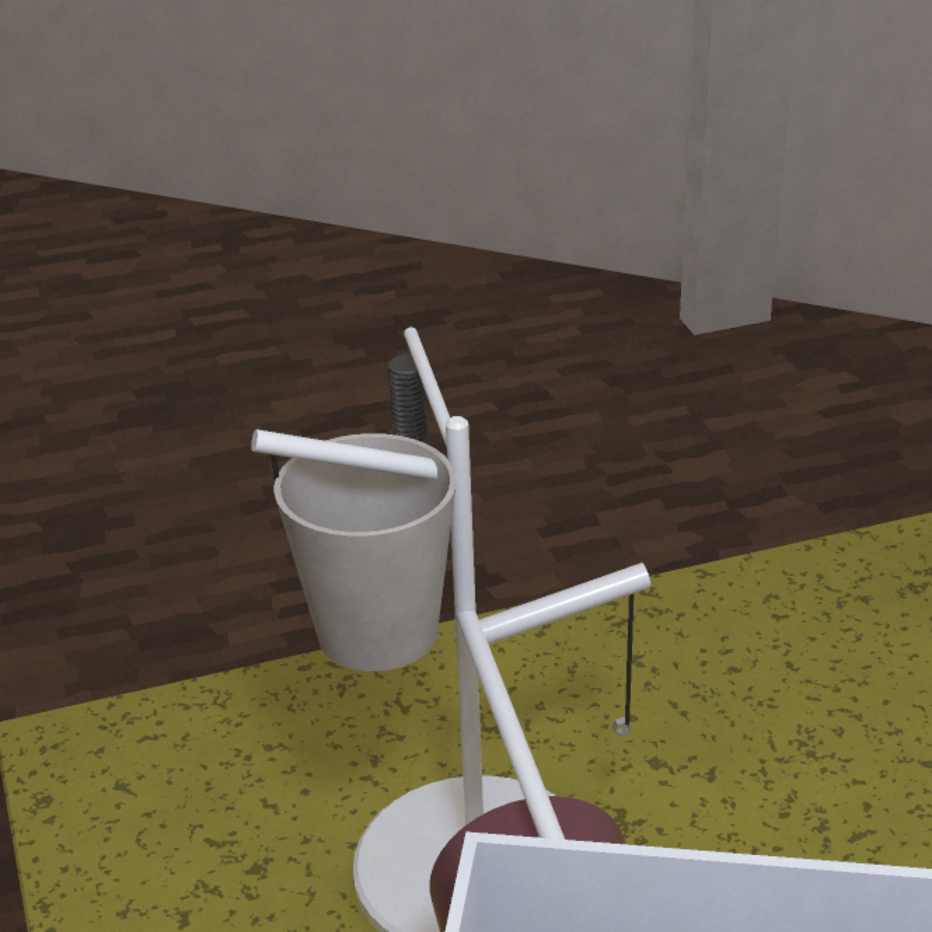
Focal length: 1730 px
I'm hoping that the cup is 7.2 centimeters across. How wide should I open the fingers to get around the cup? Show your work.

Depth ≈ 80.8 cm
Edges: (289, 541), (446, 561)
Span in pixels = √((446 − 289)² + (561 − 541)²) = 158 px
Real span = depth × span in pixels / focal length = 80.8 × 158 / 1730 = 7.4 cm
